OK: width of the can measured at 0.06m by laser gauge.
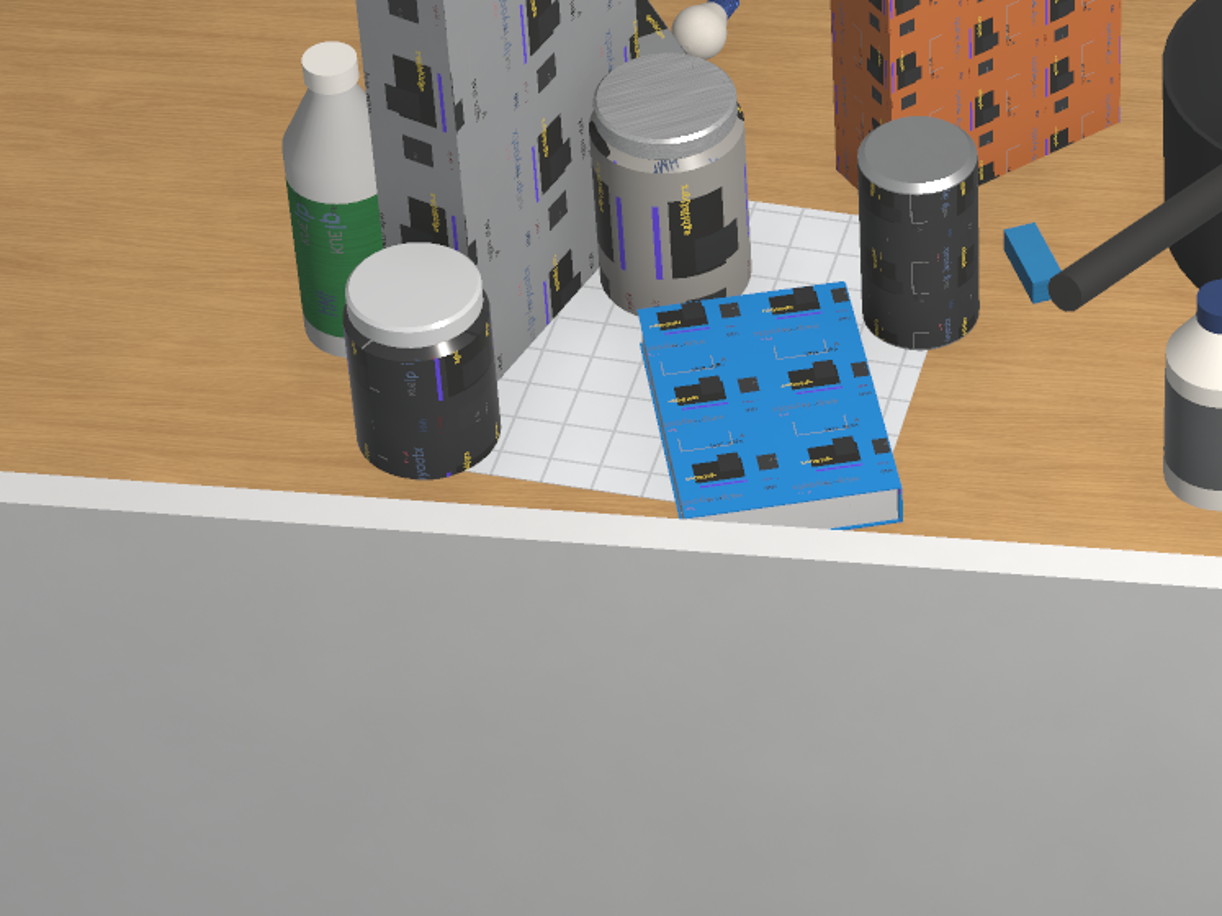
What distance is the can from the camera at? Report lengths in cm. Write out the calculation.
True size = 6.0 cm, as given
Endpoints: (862, 233), (978, 232)
Size in the image = √((978 - 862)² + (233 - 232)²) = 116 px
Focal length ≈ 5240 px
Distance = focal length × true size / size in the image = 5240 × 6.0 / 116 = 271.0 cm
